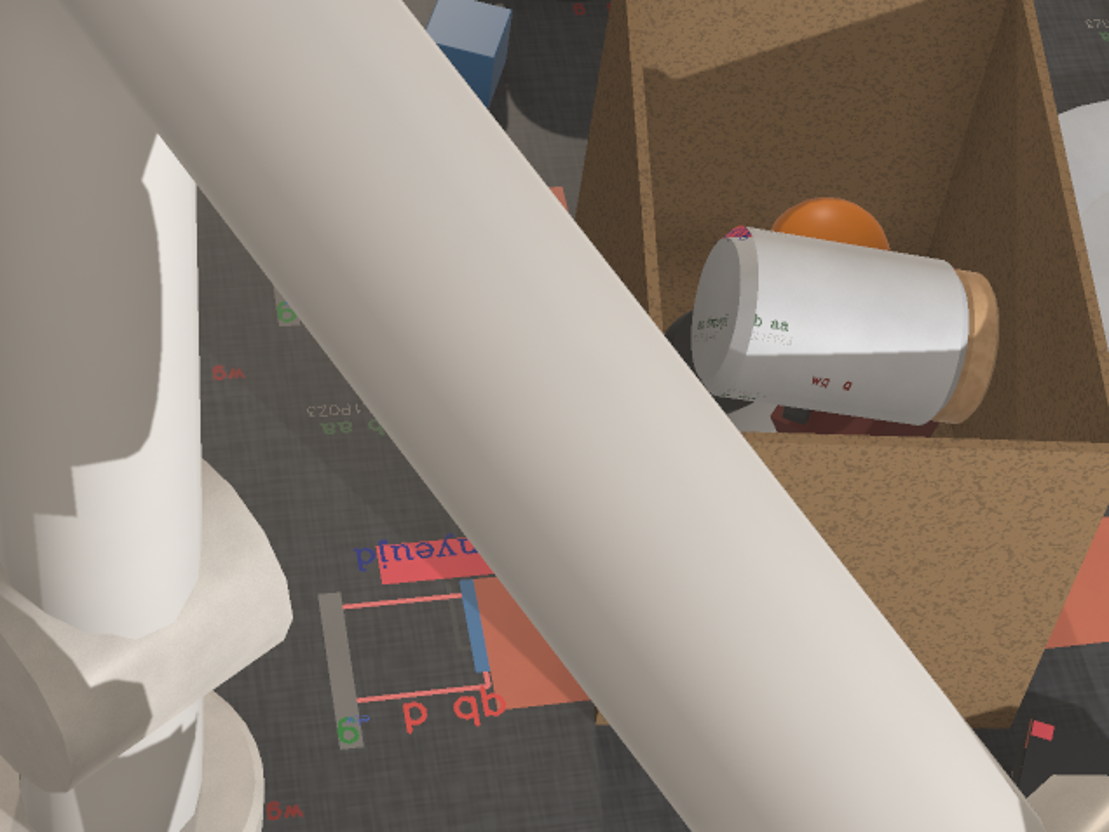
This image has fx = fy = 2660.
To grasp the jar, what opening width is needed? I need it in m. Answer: 0.074 meters
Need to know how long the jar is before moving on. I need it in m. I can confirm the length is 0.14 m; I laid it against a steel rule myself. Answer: 0.14 meters
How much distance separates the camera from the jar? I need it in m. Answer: 1.19 meters
